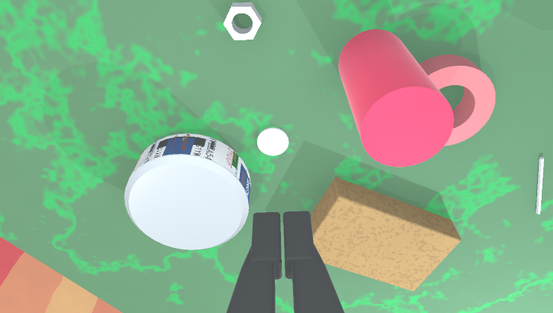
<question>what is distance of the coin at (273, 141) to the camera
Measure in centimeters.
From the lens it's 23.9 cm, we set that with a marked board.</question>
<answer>23.9 cm.</answer>
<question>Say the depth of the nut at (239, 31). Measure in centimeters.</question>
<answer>20 cm.</answer>
